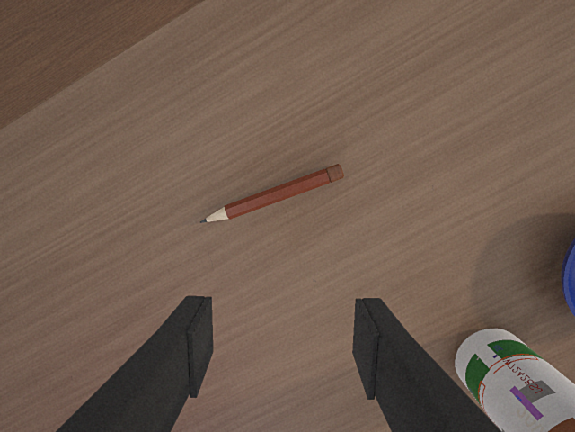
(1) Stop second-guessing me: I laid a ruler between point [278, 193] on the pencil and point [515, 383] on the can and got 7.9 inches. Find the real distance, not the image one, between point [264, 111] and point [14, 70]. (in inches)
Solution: 39.5 inches
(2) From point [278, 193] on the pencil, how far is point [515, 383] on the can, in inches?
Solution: 7.9 inches
